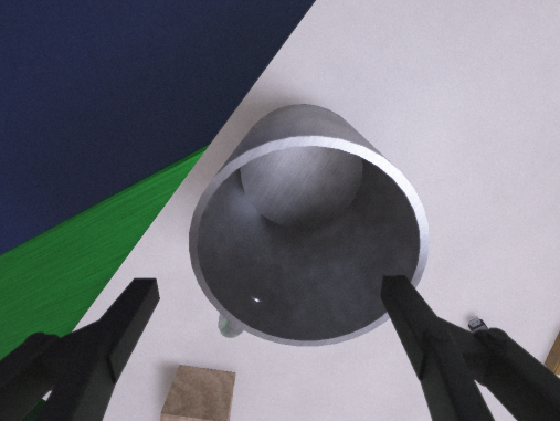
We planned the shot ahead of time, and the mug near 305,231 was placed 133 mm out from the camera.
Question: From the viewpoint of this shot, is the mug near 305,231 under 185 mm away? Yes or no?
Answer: Yes.

